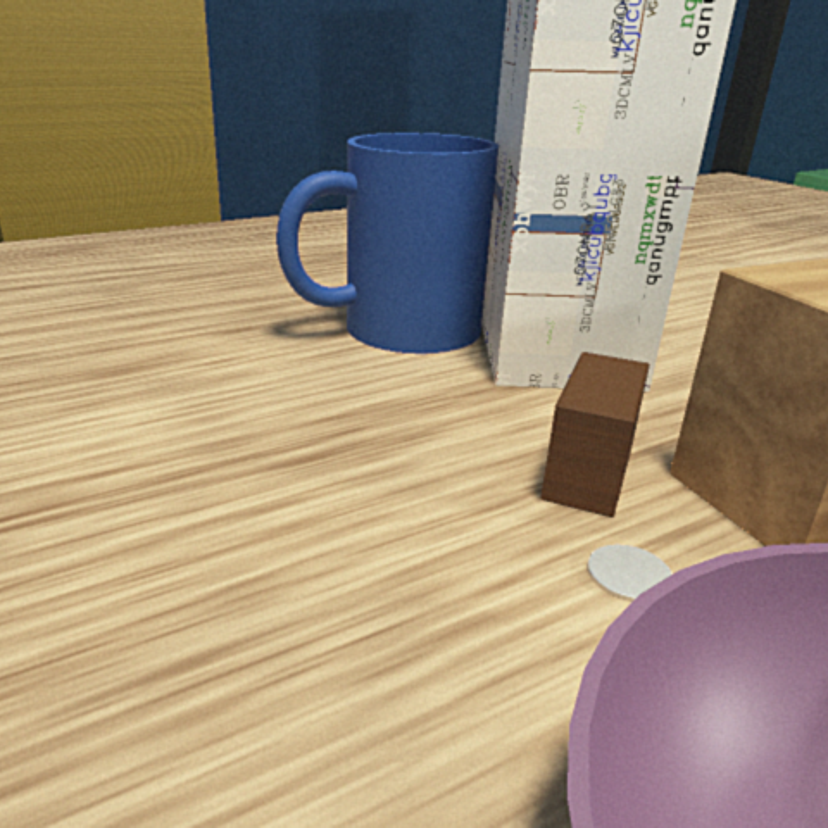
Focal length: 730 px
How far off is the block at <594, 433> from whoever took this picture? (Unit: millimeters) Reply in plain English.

221 millimetres, roughly.

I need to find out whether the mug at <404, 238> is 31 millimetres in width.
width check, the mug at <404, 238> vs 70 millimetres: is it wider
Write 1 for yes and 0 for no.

1

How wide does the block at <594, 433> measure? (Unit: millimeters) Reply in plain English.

Maybe 24 millimetres.

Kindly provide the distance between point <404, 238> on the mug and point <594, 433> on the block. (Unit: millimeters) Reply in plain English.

About 141 millimetres, straight-line.

